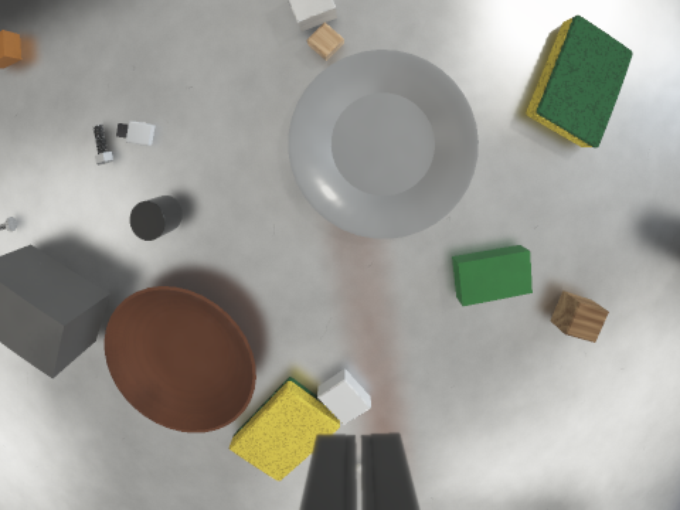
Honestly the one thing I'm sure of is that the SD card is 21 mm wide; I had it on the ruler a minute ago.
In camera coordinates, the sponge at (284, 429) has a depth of 394 mm.
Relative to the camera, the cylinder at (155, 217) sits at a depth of 333 mm.
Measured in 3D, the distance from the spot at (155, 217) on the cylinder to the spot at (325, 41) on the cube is 188 mm.
